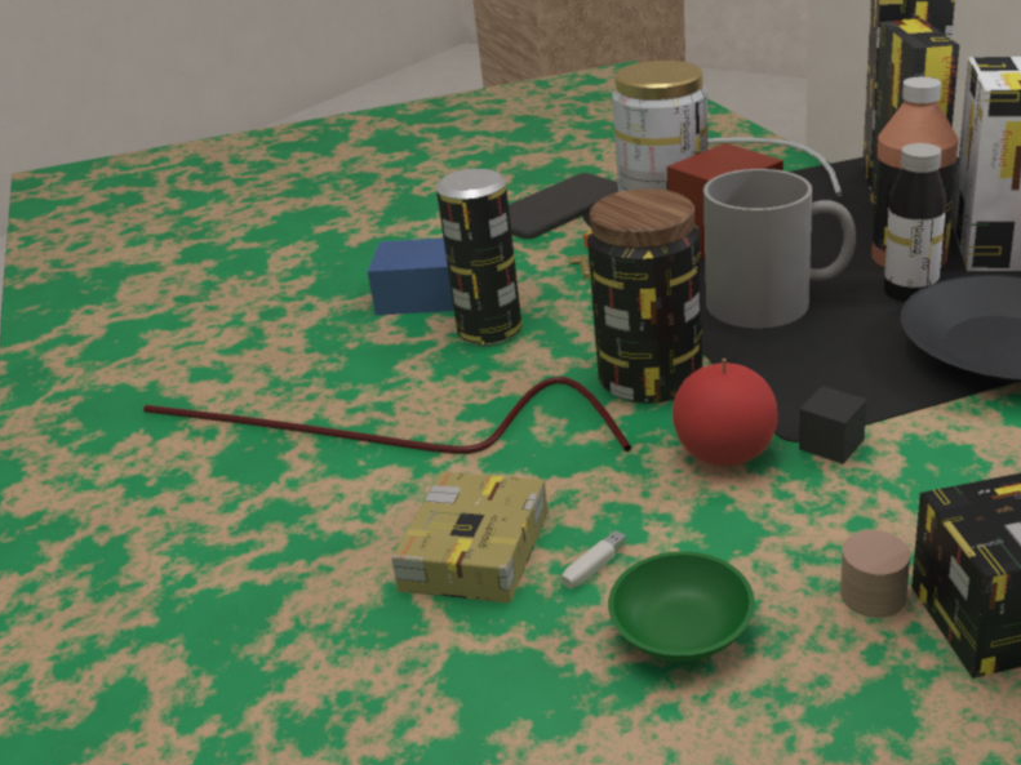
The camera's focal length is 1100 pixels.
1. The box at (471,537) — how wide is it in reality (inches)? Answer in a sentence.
The width of the box at (471,537) is 2.9 inches.
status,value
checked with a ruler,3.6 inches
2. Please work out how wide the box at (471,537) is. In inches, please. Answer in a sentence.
For the box at (471,537), the width is 3.6 inches.
